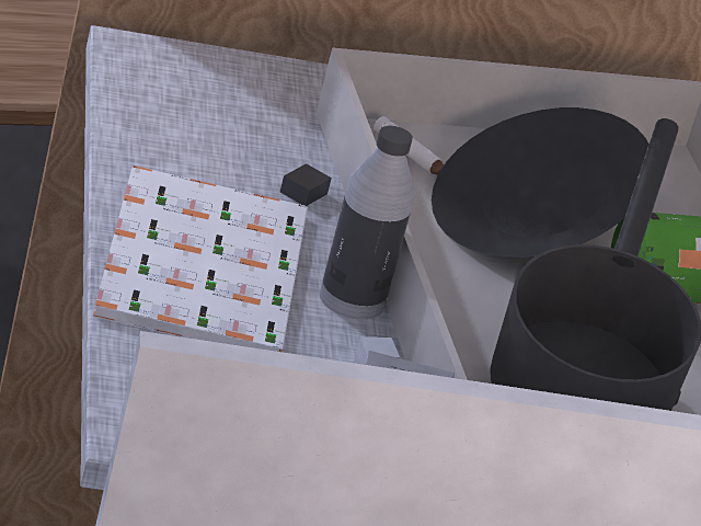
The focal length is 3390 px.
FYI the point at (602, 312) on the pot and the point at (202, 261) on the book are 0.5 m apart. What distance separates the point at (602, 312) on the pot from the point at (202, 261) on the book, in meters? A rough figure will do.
0.5
